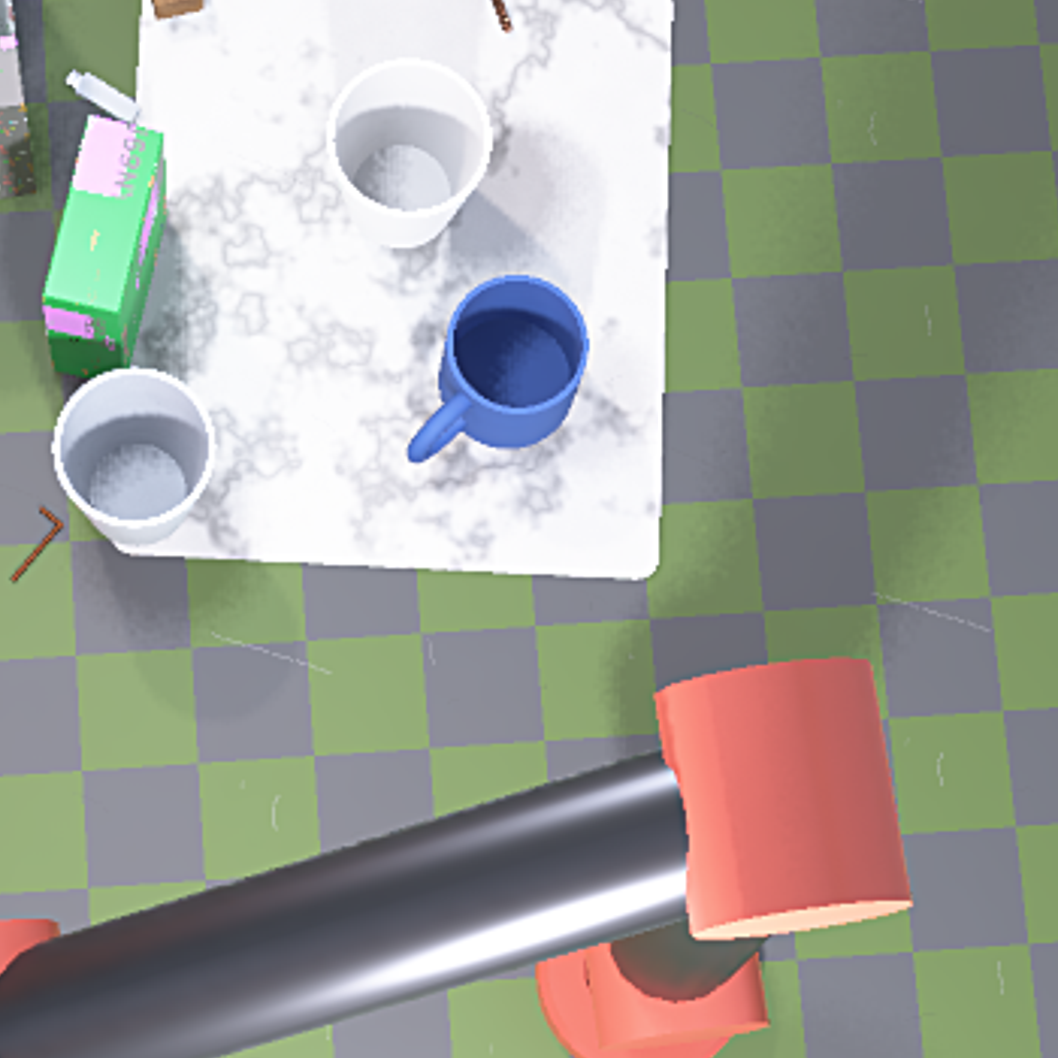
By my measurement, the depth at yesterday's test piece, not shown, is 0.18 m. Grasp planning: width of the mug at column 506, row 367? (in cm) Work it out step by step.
Distance ≈ 231.3 cm
Edge pixels: (443, 360), (569, 403)
Size in pixels = √((569 − 443)² + (403 − 360)²) = 133 px
Focal length ≈ 4610 px
True size = distance × size in pixels ÷ focal length = 231.3 × 133 ÷ 4610 = 6.7 cm
